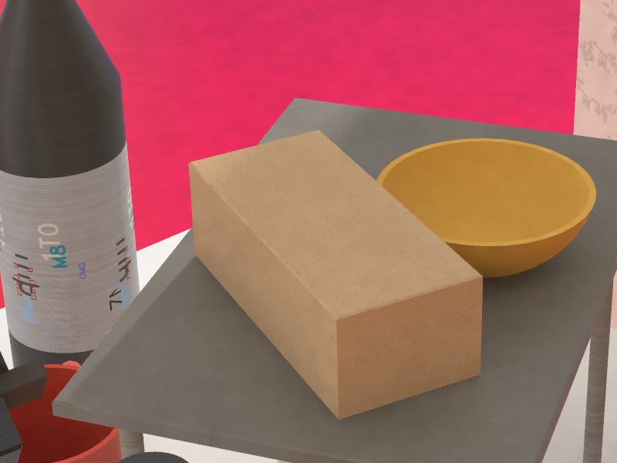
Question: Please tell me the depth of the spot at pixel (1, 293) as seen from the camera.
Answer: Estimated at 113.6 inches.

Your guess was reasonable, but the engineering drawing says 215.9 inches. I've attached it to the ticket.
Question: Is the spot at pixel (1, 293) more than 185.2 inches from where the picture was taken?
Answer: Yes.

